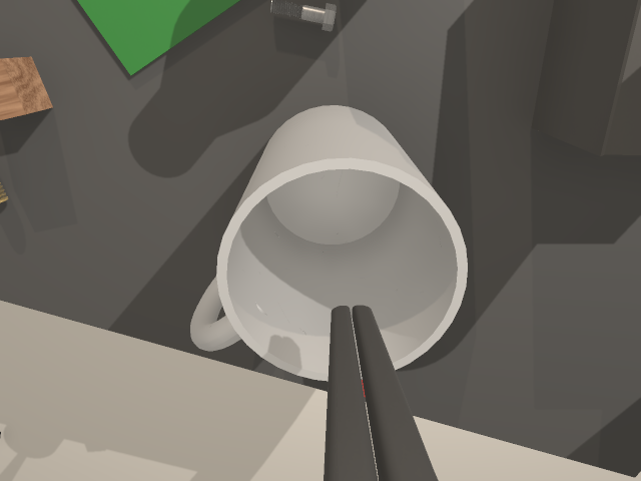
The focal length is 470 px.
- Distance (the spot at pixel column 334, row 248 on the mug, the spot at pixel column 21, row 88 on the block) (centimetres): 16
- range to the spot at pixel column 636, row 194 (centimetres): 24
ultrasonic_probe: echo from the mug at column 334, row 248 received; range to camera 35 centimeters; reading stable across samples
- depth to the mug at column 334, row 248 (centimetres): 35
